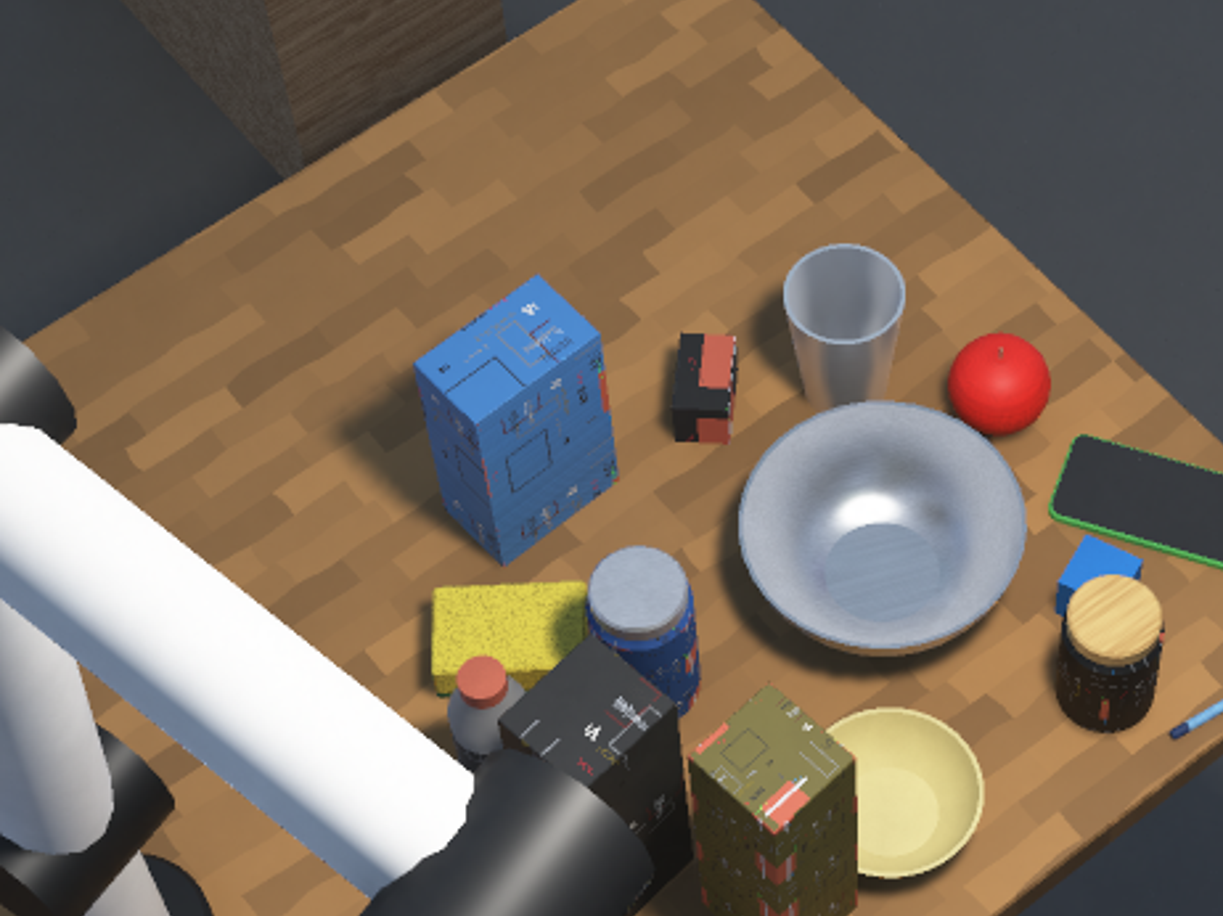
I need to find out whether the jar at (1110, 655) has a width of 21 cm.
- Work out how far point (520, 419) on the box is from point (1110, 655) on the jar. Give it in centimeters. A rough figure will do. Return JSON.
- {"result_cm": 40}
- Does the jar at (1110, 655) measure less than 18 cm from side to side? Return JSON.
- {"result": true}
